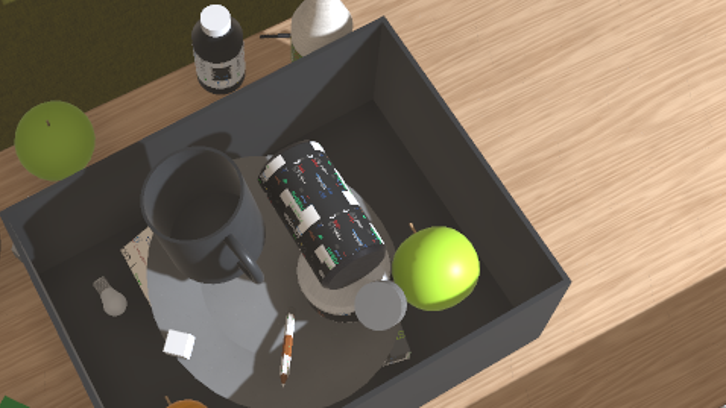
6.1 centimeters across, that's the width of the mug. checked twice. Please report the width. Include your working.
True size ≈ 6.1 cm (from the question)
So the width is 6.1 cm.
